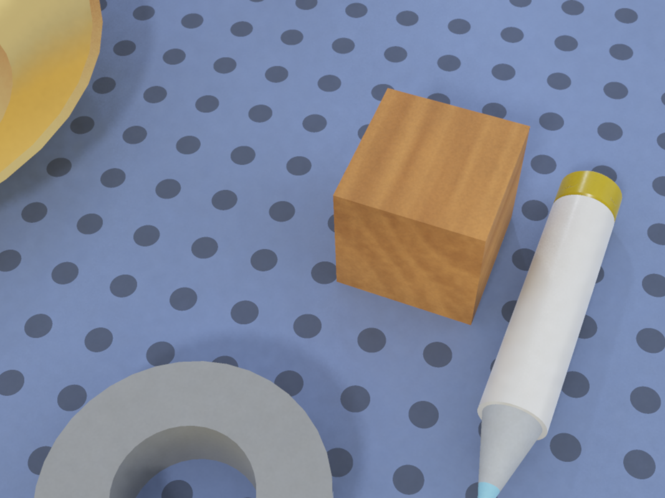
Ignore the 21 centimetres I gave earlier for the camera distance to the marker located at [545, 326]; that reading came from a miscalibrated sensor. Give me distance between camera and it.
23.5 centimetres or so.
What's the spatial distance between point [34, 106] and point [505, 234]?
Straight line: 14.3 centimetres.
